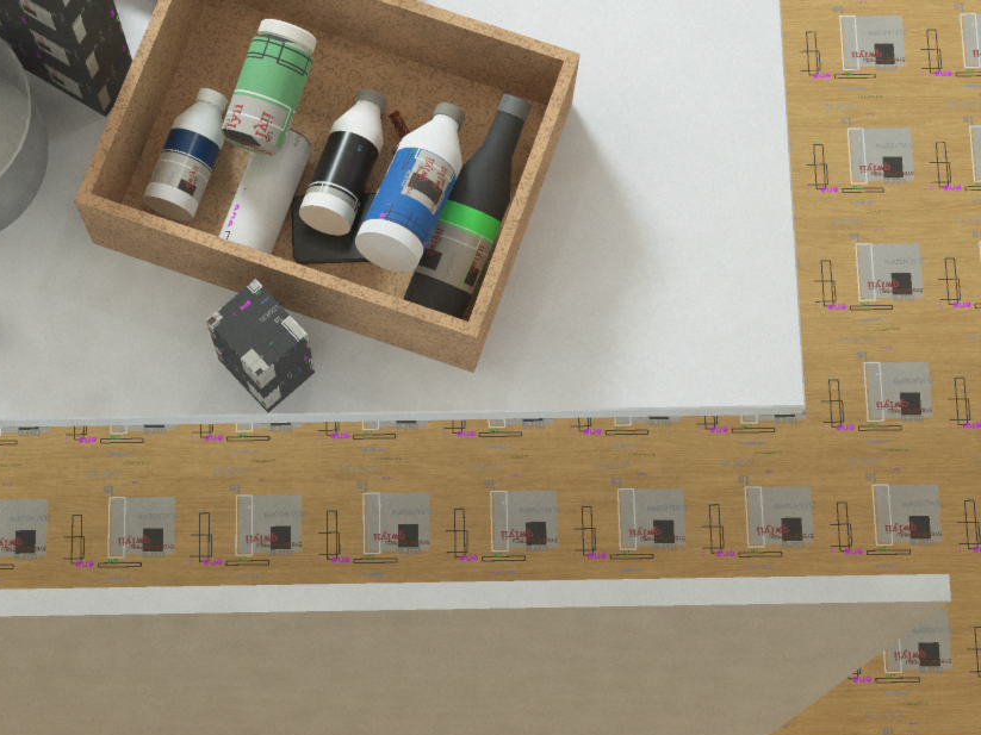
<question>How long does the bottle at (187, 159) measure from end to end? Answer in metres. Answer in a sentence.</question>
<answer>I'd put the bottle at (187, 159) at 0.13 m.</answer>
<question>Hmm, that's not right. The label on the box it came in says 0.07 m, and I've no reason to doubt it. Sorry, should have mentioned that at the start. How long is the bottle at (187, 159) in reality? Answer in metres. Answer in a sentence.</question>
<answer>It's 0.07 m.</answer>
